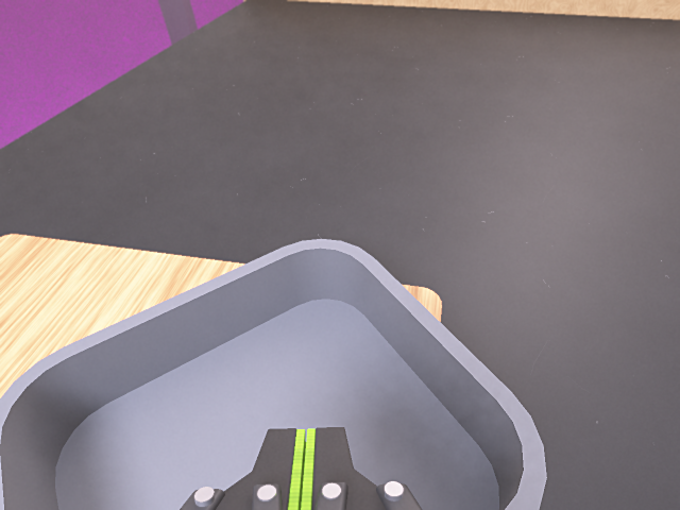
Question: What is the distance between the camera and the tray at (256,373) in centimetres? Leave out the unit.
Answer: 24.7

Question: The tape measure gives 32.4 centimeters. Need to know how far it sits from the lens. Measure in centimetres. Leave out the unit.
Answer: 32.4

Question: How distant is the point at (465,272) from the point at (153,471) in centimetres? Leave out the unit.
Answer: 28

